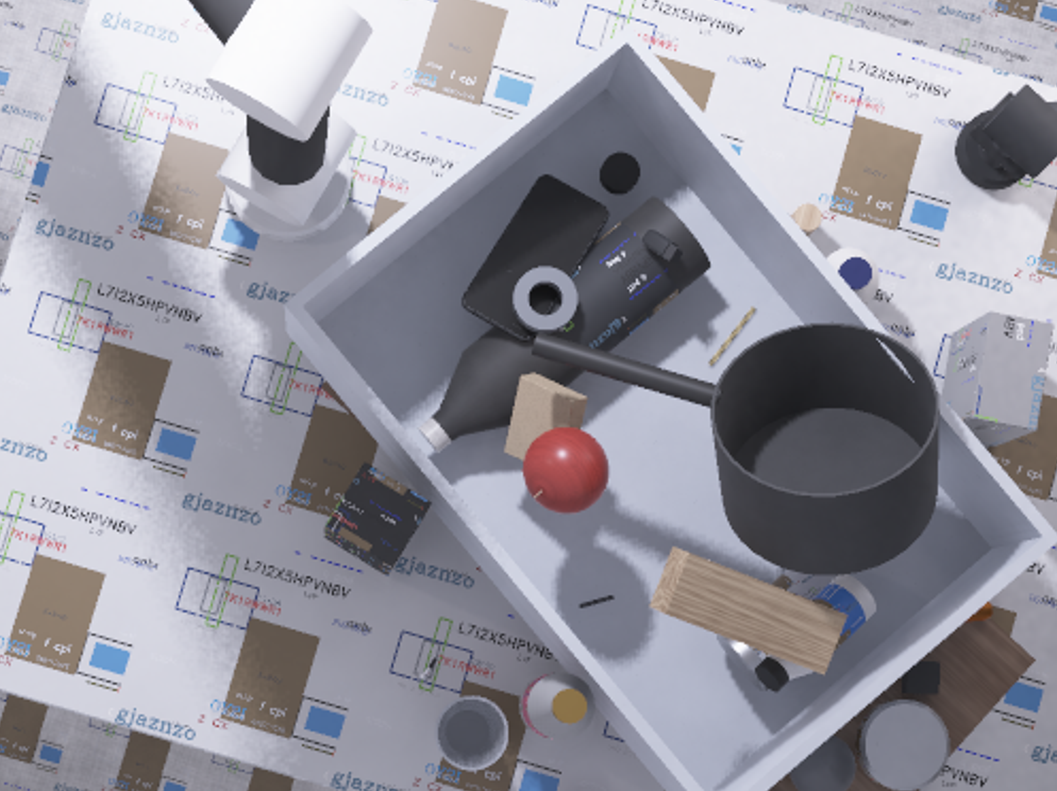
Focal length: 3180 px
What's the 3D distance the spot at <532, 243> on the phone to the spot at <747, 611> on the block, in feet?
1.4 ft
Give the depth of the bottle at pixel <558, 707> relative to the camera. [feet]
9.1 ft
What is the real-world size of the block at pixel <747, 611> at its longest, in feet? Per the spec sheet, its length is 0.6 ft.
0.6 ft
